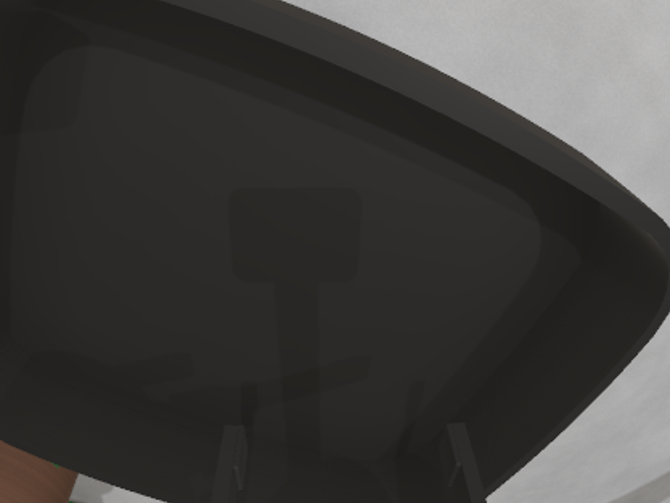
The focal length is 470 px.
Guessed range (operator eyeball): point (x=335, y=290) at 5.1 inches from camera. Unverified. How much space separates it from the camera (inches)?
approximately 6.4 inches
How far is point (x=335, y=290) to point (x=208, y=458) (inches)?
approximately 3.7 inches
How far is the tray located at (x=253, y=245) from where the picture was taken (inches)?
approximately 6 inches
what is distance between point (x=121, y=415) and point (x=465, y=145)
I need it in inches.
approximately 6.7 inches
